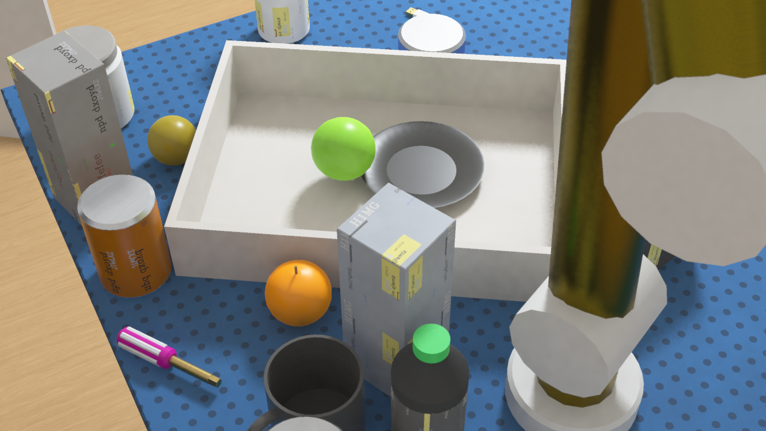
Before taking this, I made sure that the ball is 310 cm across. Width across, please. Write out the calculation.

310 cm can't be right, so I'll go by the picture.
Distance ≈ 114.9 cm
Edge pixels: (148, 132), (190, 146)
Apparent size = sqrt((190 - 148)^2 + (146 - 132)^2) = 44 px
Focal length ≈ 1030 px
True size = distance * apparent size / focal length = 114.9 * 44 / 1030 = 4.9 cm
